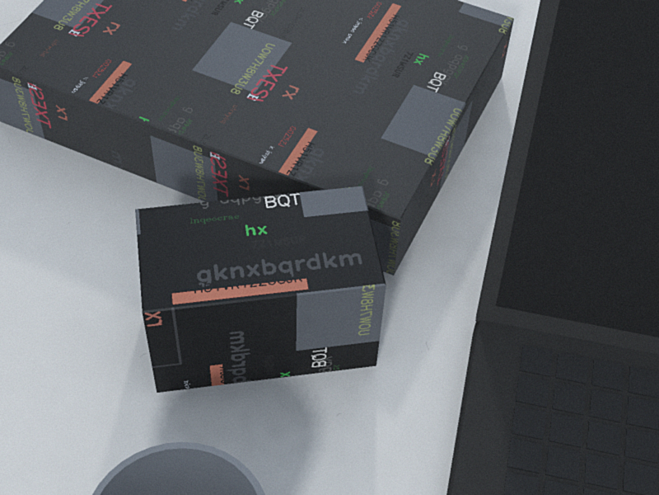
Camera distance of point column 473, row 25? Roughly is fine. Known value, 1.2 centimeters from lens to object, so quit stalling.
That 1.2 centimeters doesn't fit this picture. I'd estimate 69 centimeters.
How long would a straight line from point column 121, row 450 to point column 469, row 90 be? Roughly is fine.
around 29 centimeters
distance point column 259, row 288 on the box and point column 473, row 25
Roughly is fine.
around 26 centimeters
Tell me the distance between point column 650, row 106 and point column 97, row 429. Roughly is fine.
around 32 centimeters
